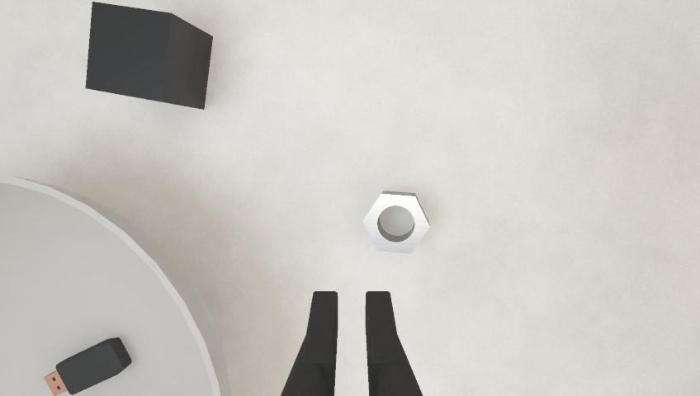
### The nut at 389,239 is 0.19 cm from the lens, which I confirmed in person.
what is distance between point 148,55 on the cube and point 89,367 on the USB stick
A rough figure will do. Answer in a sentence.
That's roughly 0.16 m.

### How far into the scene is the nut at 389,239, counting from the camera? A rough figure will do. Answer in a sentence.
About 0.19 m, going by the photo. Is 0.19 cm a typo?

